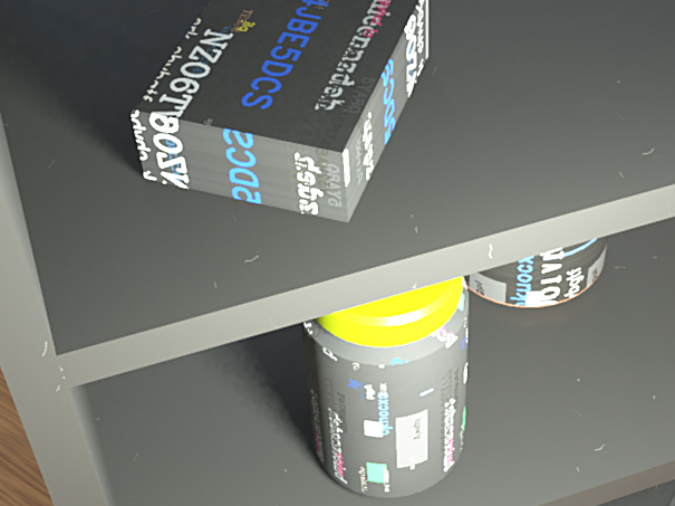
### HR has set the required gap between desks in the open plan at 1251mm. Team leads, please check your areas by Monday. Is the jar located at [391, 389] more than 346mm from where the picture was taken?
yes

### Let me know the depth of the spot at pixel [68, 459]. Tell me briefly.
Roughly 395mm.

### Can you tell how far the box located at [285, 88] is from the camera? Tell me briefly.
Approximately 393mm.

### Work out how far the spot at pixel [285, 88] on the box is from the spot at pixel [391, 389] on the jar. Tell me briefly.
Estimated: 122mm.

